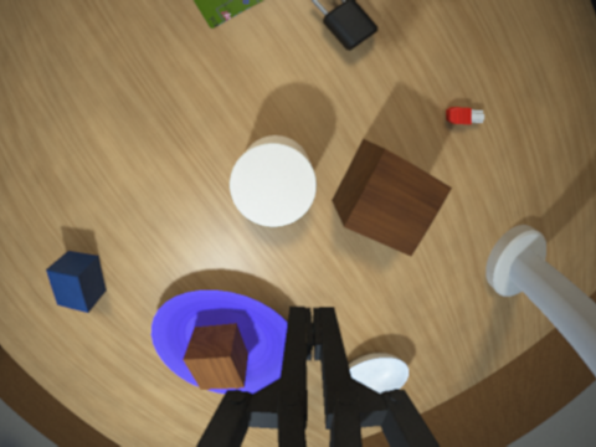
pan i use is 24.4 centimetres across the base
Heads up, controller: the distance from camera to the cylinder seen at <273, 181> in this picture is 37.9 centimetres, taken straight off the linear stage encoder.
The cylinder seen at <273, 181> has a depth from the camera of 37.9 centimetres.
